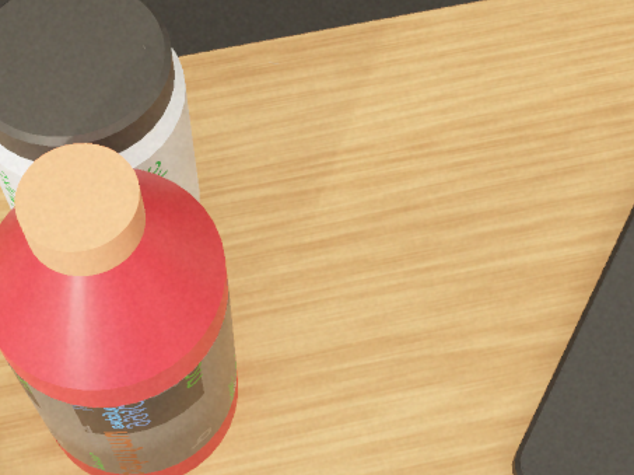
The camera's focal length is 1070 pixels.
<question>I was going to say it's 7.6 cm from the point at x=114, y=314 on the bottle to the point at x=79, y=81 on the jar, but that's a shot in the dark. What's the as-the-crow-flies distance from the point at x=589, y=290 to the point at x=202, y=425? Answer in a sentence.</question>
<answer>Between the point at x=589, y=290 and the point at x=202, y=425, the distance is 15.5 cm.</answer>
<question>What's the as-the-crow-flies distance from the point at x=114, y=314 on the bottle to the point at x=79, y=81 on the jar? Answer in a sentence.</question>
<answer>The distance from the point at x=114, y=314 on the bottle to the point at x=79, y=81 on the jar is 8.7 cm.</answer>
